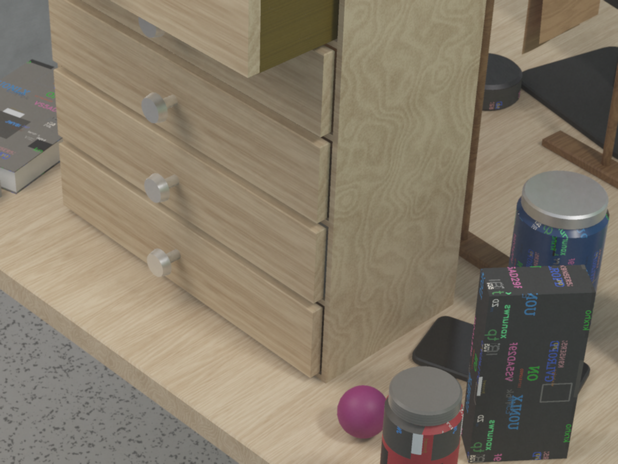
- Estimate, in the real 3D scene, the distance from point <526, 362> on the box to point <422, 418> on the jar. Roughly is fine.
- 6 inches.
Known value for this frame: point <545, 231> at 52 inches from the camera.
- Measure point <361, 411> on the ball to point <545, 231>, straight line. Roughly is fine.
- 9 inches.
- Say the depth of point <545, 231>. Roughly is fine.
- 52 inches.
